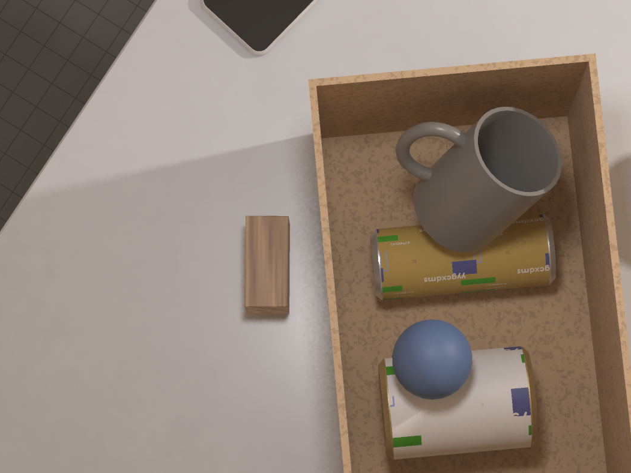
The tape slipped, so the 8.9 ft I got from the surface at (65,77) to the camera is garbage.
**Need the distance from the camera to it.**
About 8 ft.

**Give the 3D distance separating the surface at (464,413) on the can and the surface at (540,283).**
About 0.4 ft.

